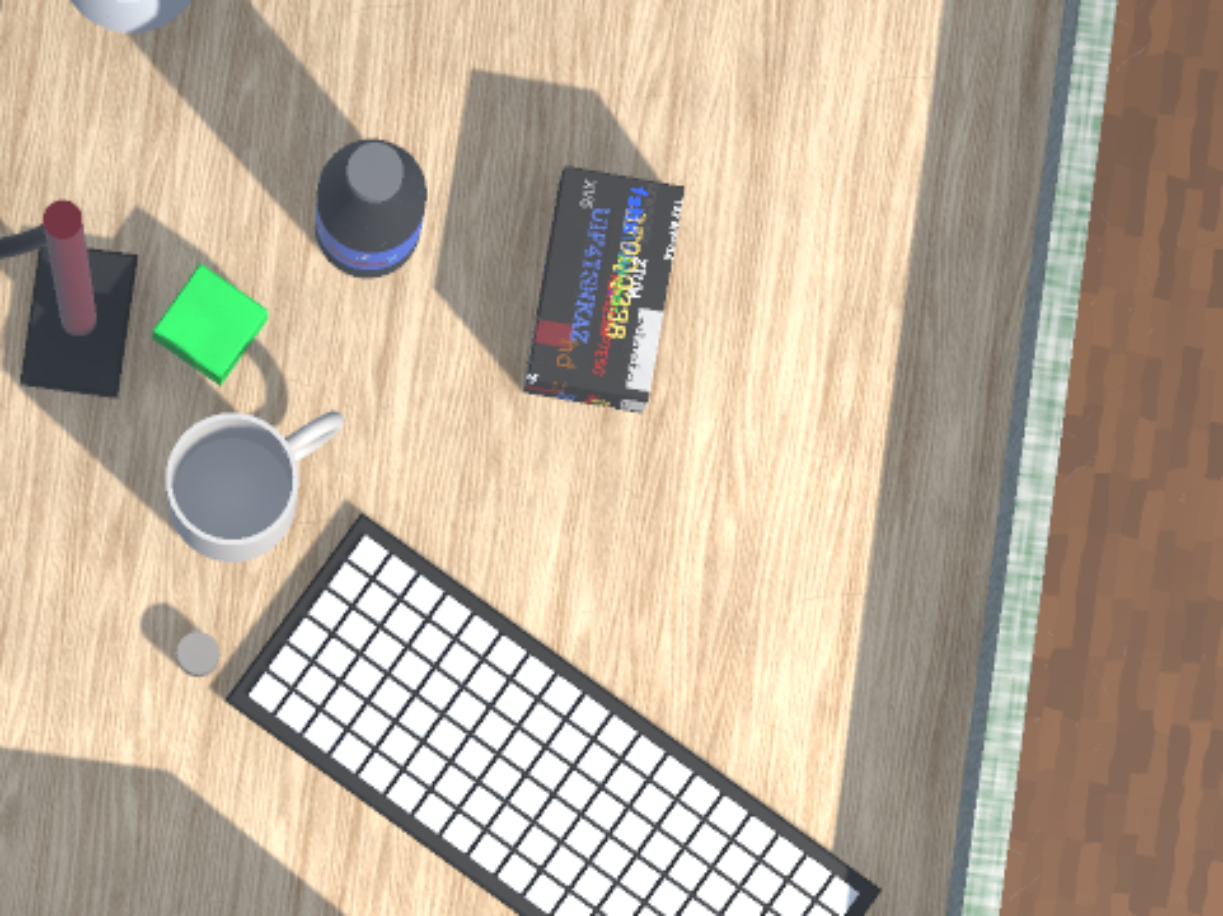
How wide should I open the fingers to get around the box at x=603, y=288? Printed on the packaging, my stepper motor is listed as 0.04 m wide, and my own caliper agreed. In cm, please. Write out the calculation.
Distance ≈ 440.1 cm
Endpoints: (542, 279), (665, 300)
Apparent span = √((665 − 542)² + (300 − 279)²) = 125 px
Focal length ≈ 7950 px
True span = distance × apparent span / focal length = 440.1 × 125 / 7950 = 6.9 cm
